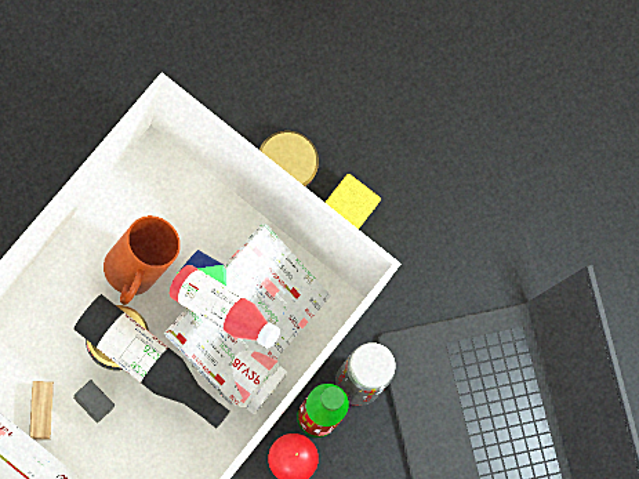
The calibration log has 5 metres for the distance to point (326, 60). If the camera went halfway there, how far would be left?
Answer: Going by the figure you gave, it's 2.5 metres.
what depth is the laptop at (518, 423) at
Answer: That's 4.87 metres.
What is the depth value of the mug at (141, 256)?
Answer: The camera is 4.85 metres from the mug at (141, 256).
